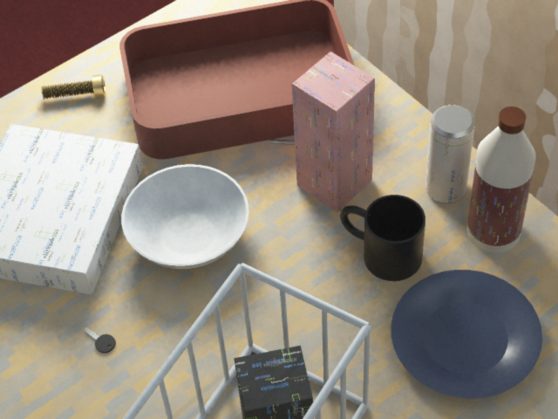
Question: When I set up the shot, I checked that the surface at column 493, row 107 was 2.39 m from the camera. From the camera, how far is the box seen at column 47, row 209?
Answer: 1.95 m

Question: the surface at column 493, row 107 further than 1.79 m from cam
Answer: yes

